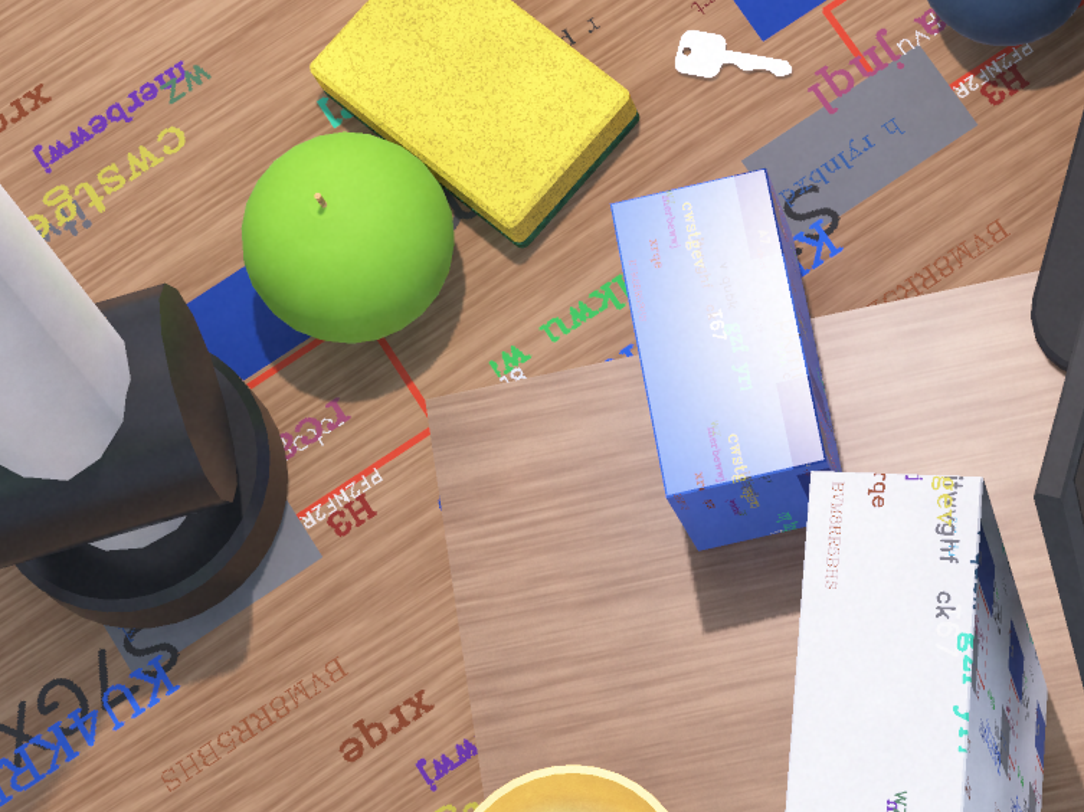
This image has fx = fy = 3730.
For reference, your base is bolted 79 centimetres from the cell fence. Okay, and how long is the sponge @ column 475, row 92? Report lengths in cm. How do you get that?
Depth ≈ 150.0 cm
Edge pixels: (365, 4), (586, 179)
Size in the image = √((586 - 365)² + (179 - 4)²) = 282 px
Physical size = depth · size in the image / focal length = 150.0 · 282 / 3730 = 11.3 cm
